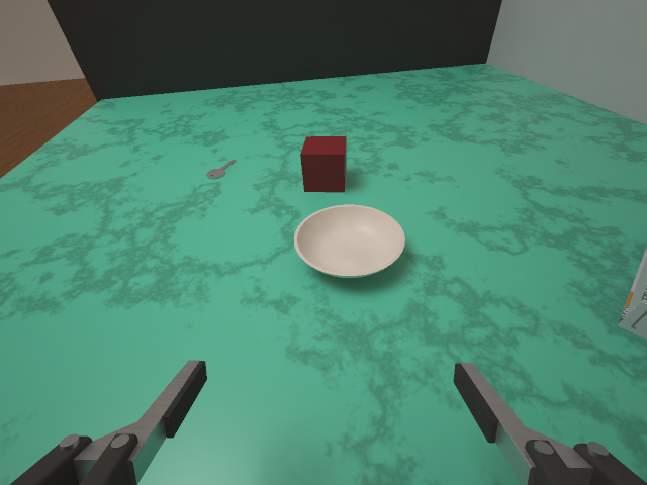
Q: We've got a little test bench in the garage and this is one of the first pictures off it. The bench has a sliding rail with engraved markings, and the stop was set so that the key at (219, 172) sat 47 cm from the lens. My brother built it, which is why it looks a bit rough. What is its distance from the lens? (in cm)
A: 47 cm
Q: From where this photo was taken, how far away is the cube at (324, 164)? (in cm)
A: About 39 cm
